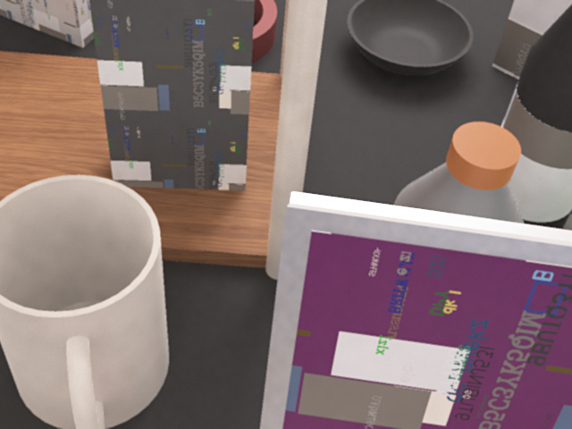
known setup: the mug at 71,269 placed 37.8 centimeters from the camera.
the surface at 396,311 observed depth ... 23 centimeters.
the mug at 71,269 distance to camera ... 37.8 centimeters.
